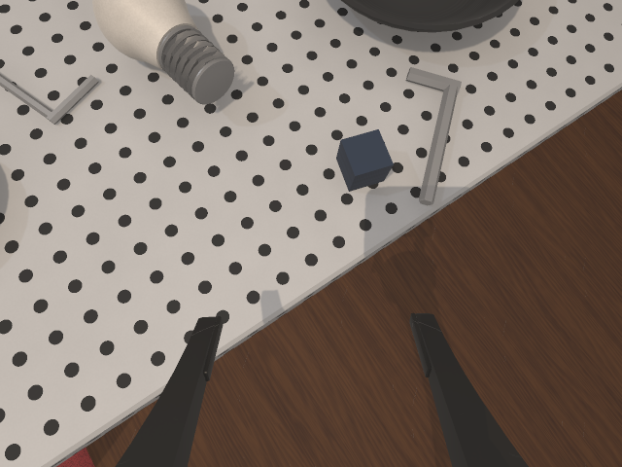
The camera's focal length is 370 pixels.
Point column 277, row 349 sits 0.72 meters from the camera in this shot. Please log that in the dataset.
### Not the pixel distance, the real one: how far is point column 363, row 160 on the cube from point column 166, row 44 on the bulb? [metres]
0.091

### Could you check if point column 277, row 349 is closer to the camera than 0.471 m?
Nope

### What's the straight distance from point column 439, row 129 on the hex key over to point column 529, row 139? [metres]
0.046

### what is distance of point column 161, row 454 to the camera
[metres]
0.072

